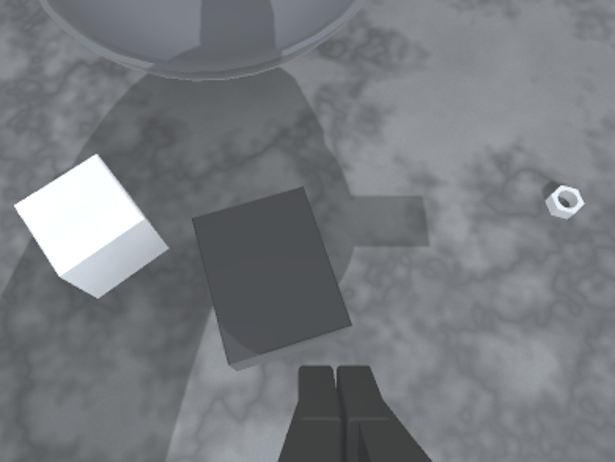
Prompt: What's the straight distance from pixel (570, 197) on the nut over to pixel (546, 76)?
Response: 0.072 m.

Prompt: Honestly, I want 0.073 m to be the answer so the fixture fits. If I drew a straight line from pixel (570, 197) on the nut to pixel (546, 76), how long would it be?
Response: 0.072 m.

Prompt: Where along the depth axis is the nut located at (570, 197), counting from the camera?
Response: 0.224 m.

